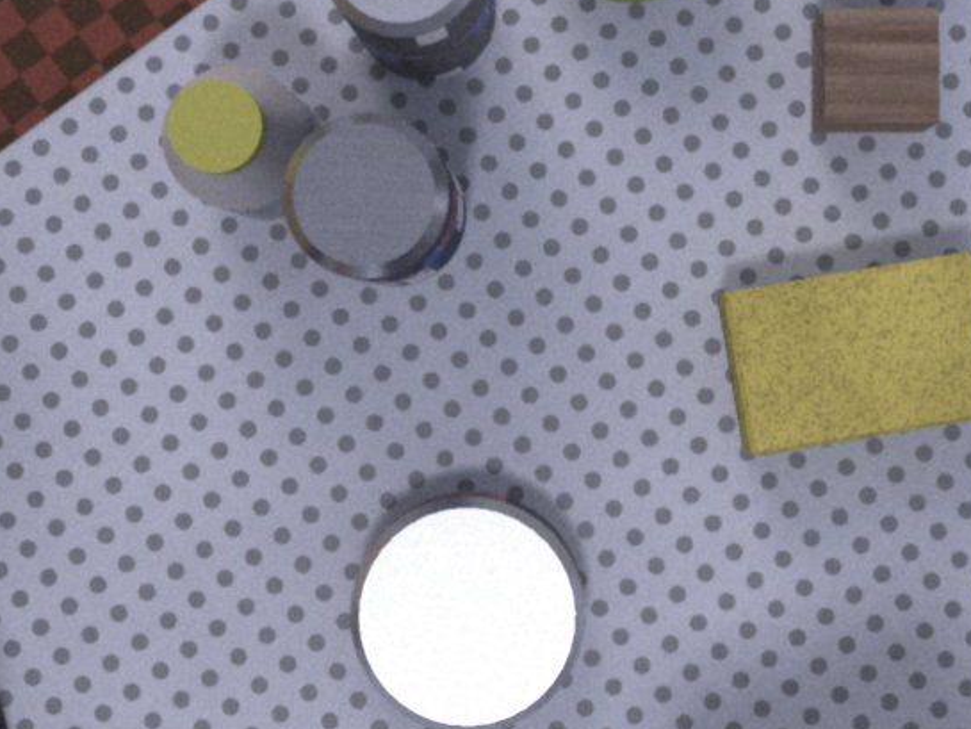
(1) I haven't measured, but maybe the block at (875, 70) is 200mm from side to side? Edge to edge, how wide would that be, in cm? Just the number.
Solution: 4.6
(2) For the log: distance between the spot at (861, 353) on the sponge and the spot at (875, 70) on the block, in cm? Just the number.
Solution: 10.2
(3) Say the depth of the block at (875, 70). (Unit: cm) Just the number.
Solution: 78.1
